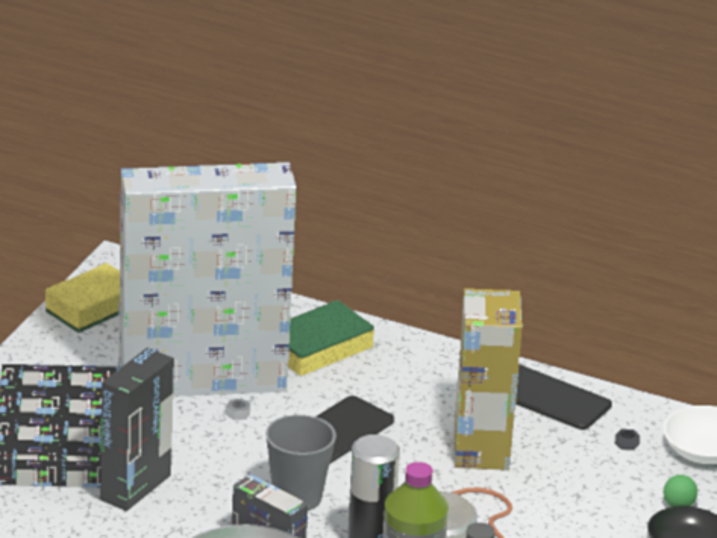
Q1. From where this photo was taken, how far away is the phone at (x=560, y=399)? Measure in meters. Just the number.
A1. 4.43

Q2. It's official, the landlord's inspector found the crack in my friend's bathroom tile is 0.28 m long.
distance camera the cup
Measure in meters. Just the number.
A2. 4.2

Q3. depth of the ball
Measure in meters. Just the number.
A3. 4.23

